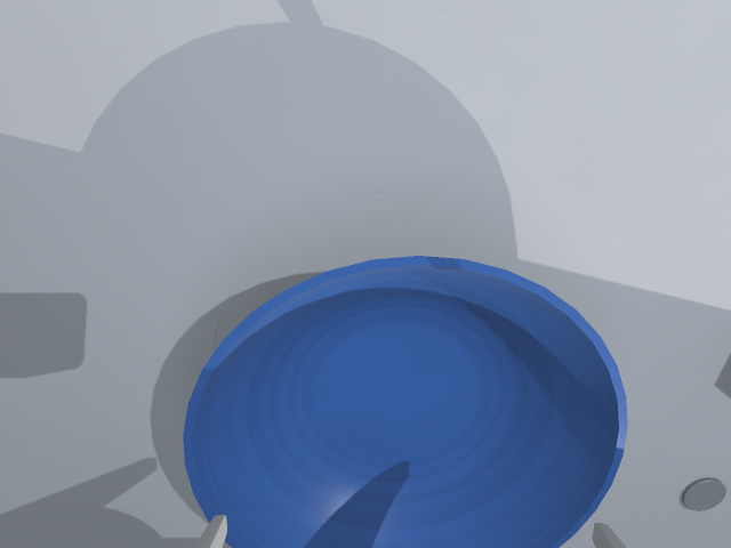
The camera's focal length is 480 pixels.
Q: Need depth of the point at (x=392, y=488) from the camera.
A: It's roughly 21.8 cm from the lens.
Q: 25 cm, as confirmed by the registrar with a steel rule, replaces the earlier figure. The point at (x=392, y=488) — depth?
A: 25 cm, as you mentioned.
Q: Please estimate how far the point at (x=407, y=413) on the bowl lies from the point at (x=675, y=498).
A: 17 cm
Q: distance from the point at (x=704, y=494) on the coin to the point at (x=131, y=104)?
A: 34.7 cm
